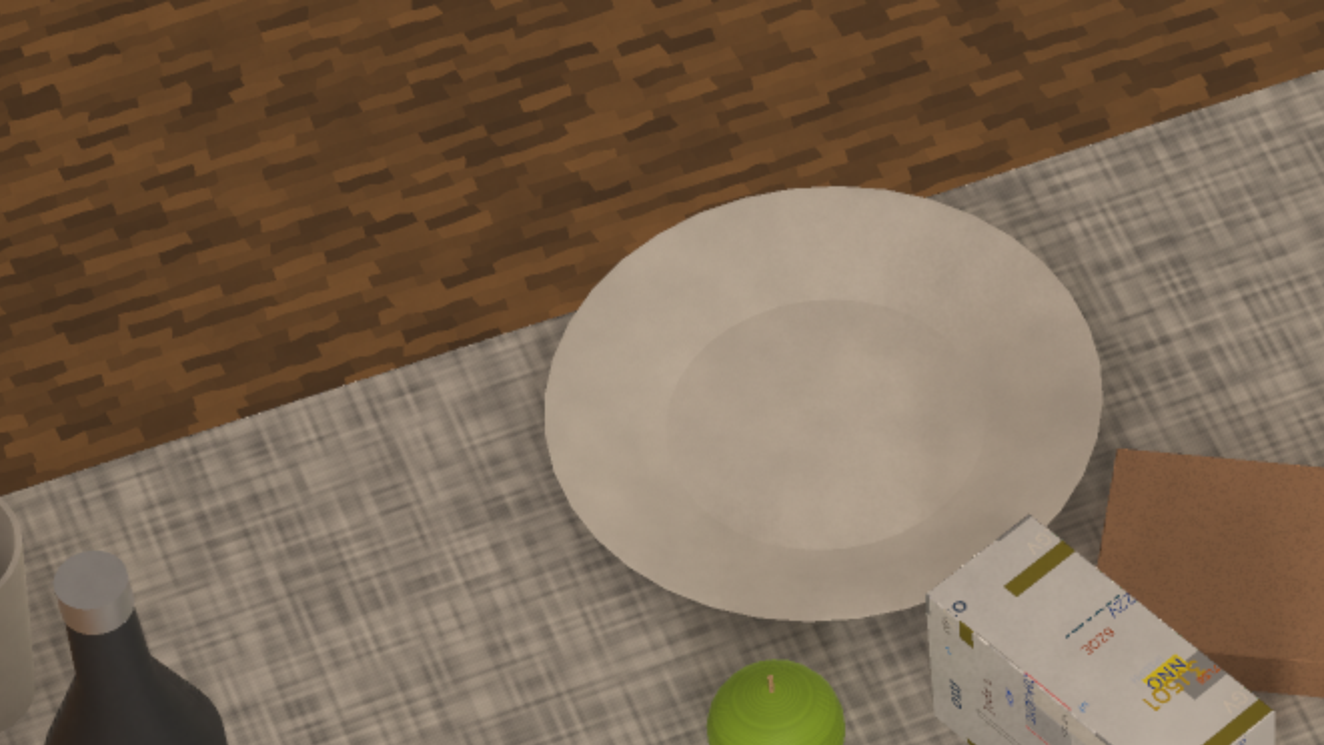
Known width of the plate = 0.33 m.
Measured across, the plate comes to 0.33 m.
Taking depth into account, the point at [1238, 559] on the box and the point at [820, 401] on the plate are 0.29 m apart.
